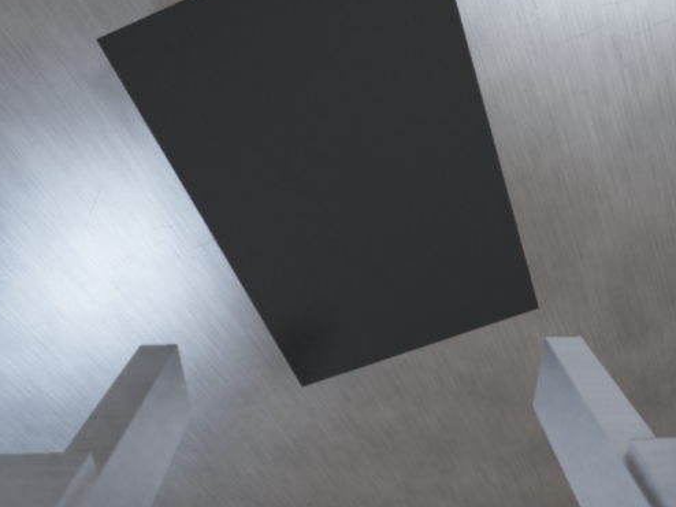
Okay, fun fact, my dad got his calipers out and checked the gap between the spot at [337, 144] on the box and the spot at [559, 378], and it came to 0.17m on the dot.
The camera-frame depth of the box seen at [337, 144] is 0.248m.
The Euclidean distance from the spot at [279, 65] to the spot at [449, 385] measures 0.301m.
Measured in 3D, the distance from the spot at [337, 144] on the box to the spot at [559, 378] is 0.17m.
